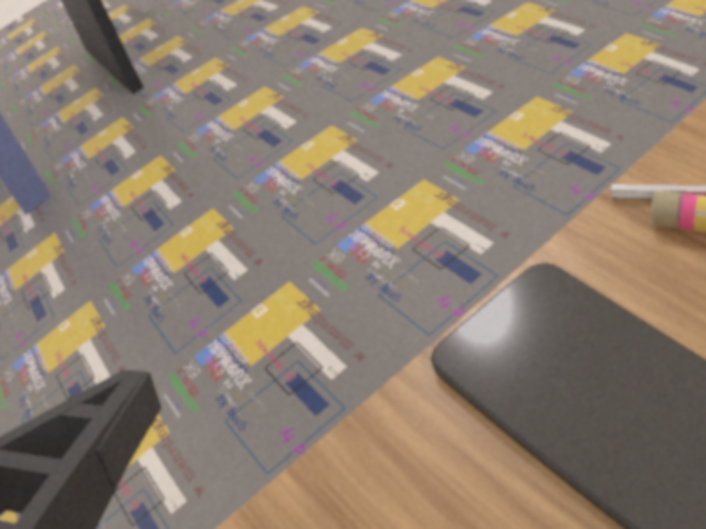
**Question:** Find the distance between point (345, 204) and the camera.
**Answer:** 1625 millimetres.

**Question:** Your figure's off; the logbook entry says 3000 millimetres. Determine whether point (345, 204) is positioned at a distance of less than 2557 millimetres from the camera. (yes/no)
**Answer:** No.

